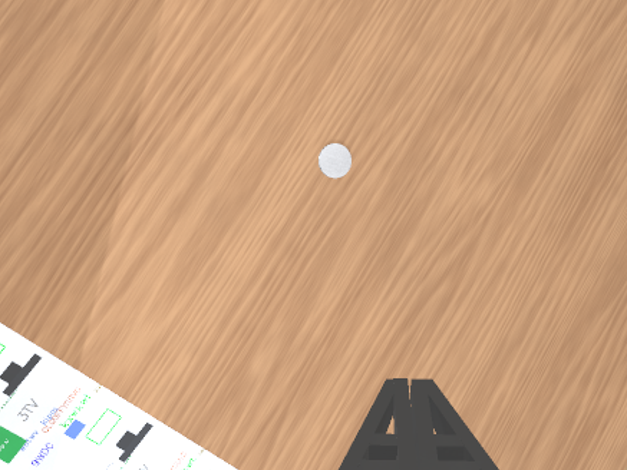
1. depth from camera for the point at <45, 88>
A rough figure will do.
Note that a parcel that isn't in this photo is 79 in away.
14 in
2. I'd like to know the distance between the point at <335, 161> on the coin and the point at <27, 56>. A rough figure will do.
7 in
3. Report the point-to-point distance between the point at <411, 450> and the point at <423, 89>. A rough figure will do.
13 in
